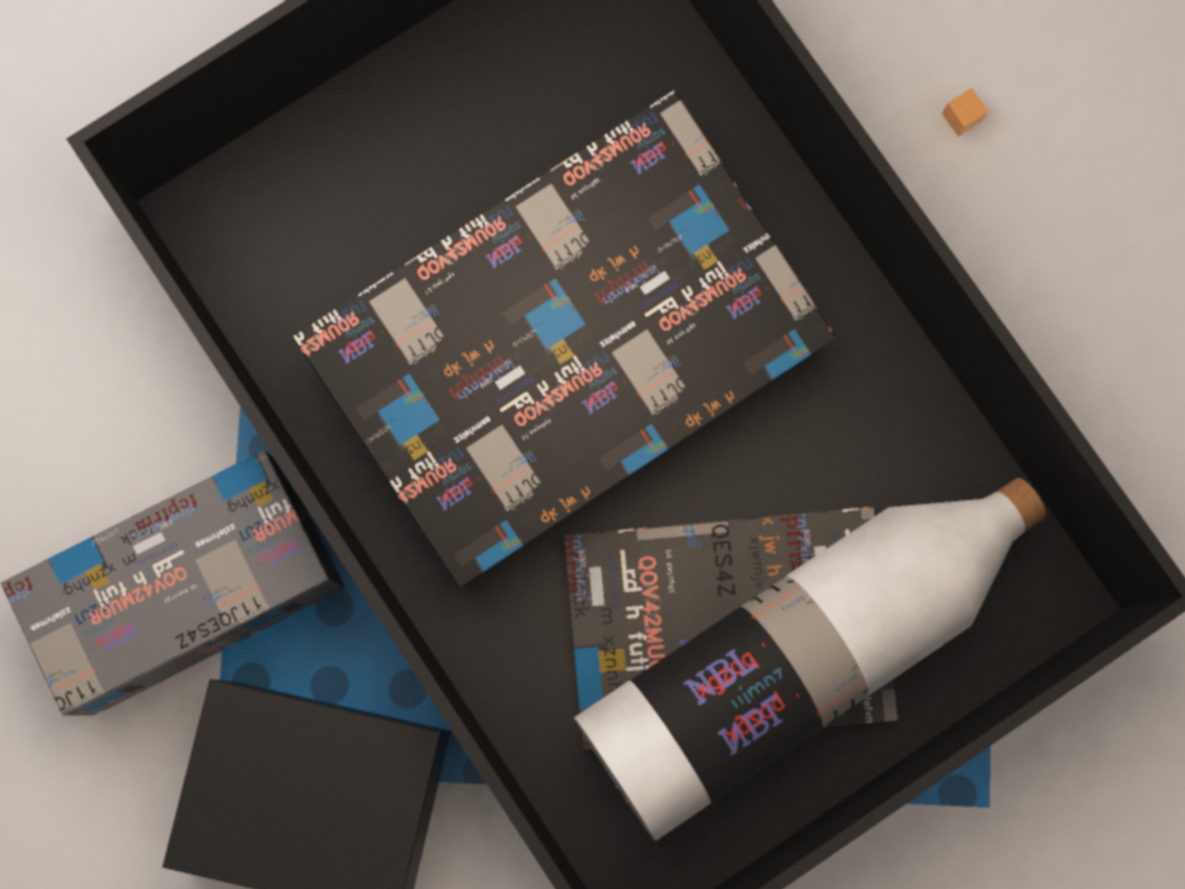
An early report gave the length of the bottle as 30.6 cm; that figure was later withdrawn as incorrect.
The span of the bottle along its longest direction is 31.4 cm.
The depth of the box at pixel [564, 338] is 103.3 cm.
